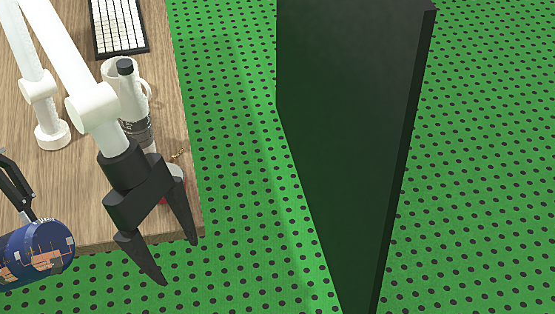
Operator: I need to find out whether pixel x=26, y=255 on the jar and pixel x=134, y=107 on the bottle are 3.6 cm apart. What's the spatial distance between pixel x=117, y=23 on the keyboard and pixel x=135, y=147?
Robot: 85.2 cm
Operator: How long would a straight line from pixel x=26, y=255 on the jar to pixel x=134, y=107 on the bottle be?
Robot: 58.5 cm
